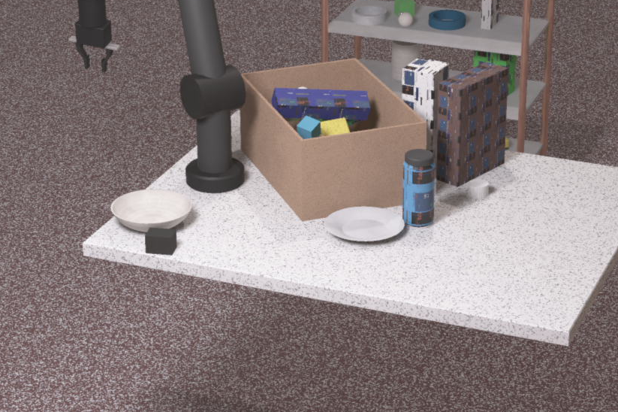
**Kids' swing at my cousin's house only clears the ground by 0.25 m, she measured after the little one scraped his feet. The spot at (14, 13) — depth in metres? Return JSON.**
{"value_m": 6.78}

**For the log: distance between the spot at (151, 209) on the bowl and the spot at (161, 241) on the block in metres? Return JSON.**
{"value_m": 0.19}

